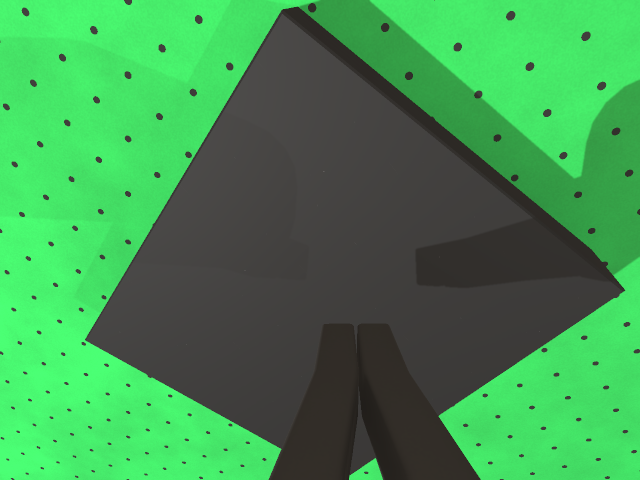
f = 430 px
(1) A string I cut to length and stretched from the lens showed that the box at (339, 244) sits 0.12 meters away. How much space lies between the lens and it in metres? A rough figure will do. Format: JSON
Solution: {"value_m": 0.12}
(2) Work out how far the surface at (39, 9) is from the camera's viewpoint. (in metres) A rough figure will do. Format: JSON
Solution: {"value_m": 0.12}
